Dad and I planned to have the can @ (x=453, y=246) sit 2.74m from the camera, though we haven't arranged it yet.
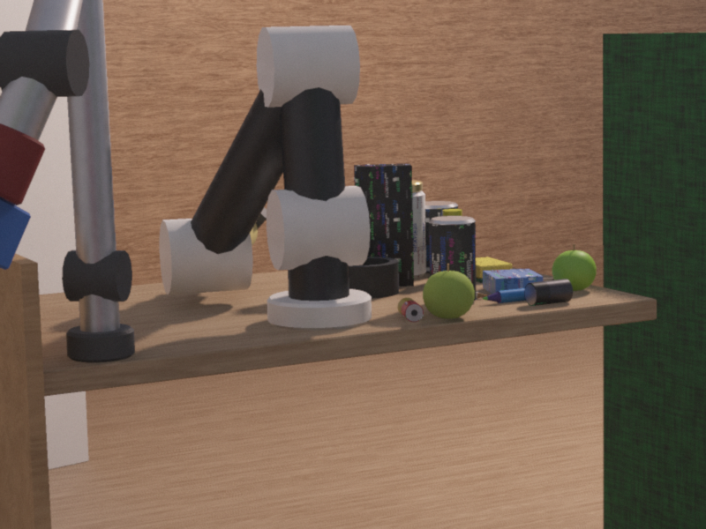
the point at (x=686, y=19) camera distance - 6.77m
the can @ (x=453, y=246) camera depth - 2.27m
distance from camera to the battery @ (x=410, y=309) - 2.16m
